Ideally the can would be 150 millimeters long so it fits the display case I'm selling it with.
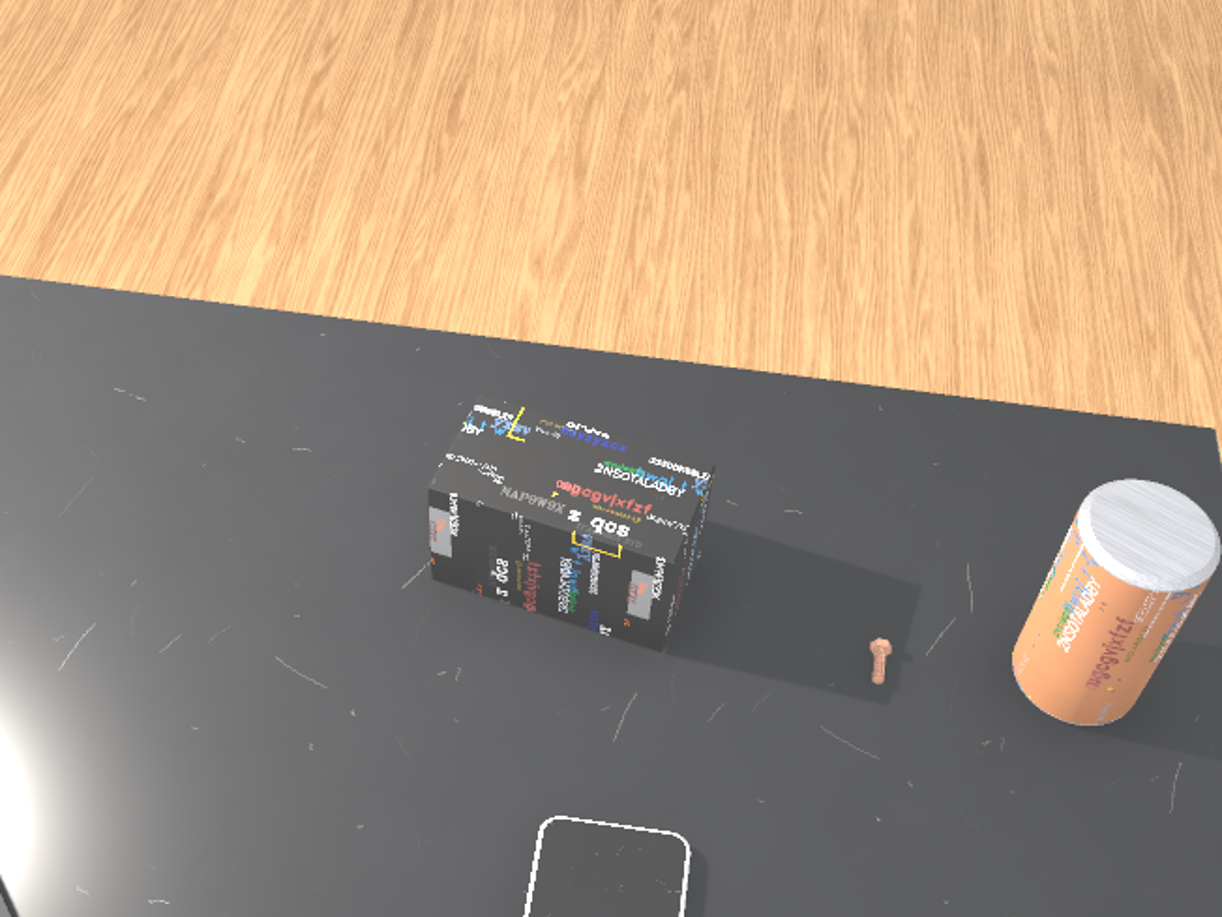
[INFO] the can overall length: 131 millimeters.
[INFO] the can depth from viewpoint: 711 millimeters.
